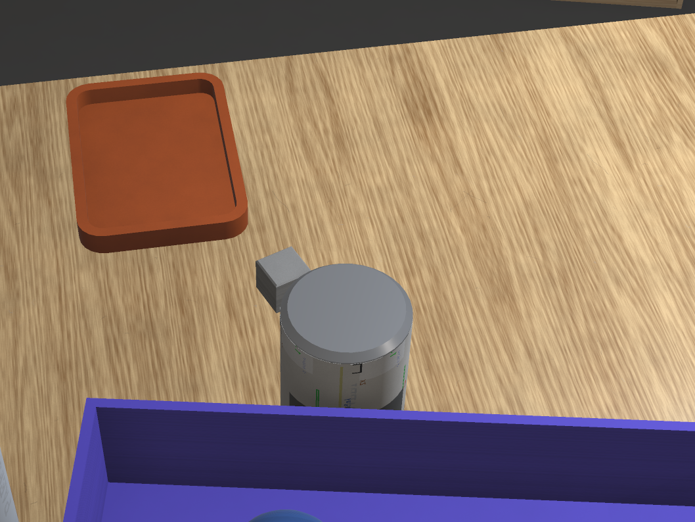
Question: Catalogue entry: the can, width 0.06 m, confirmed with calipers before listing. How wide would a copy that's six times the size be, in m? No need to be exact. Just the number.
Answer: 0.36

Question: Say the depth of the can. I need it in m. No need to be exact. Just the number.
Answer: 0.64

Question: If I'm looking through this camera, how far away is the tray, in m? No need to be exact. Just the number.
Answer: 0.85

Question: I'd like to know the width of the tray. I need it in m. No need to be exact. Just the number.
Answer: 0.1

